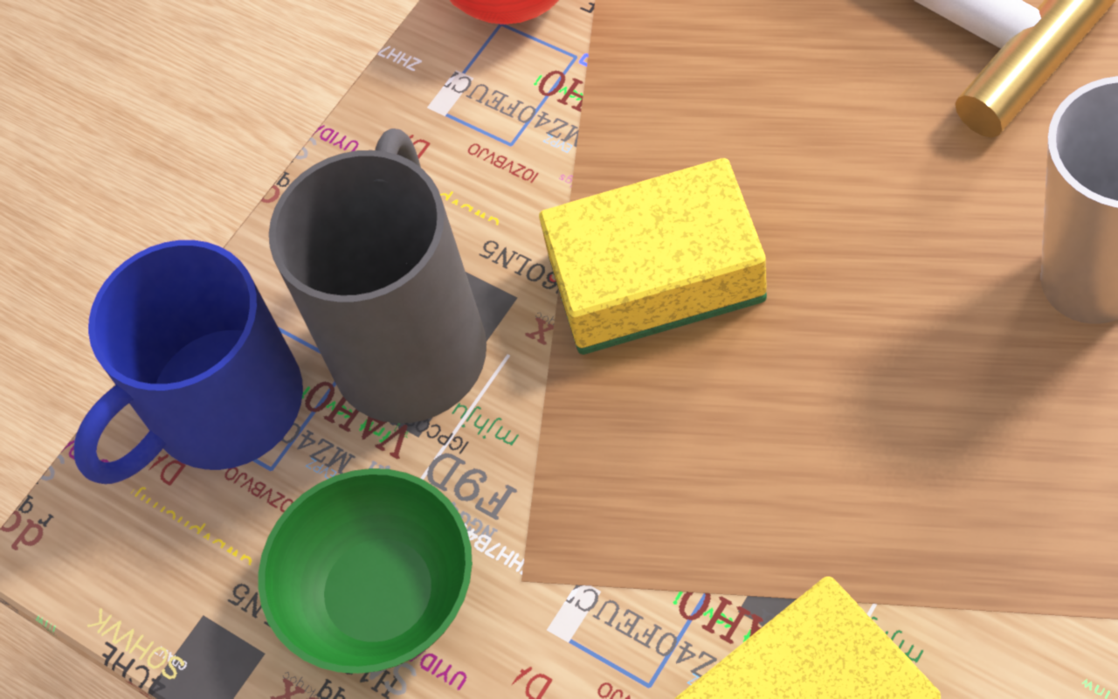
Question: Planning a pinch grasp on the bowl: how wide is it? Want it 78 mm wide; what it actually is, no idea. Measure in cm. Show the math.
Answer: Depth ≈ 76.7 cm
Opposite edges: (288, 648), (442, 493)
Size in pixels = sqrt((442 - 288)^2 + (648 - 493)^2) = 218 px
Focal length ≈ 1780 px
True size = depth * size in pixels / focal length = 76.7 * 218 / 1780 = 9.4 cm
